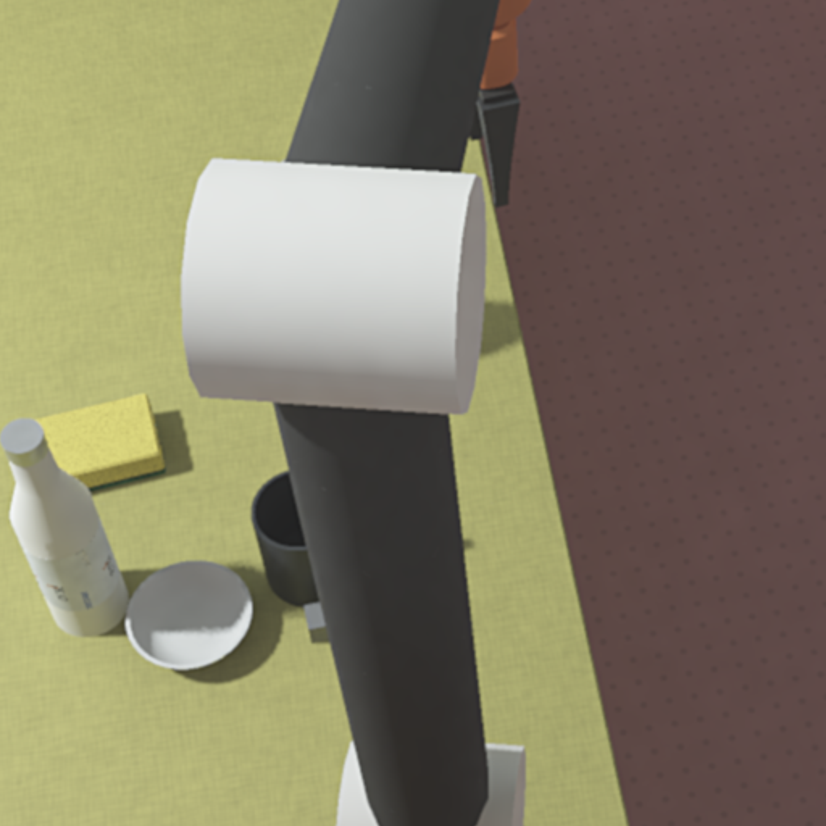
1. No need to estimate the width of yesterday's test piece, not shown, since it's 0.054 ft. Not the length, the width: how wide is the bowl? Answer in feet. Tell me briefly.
I'd put it at 0.3 ft.
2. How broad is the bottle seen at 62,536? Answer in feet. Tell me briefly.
Probably around 0.2 ft.
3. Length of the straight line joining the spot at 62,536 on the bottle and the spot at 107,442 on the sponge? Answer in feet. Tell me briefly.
approx 0.6 ft
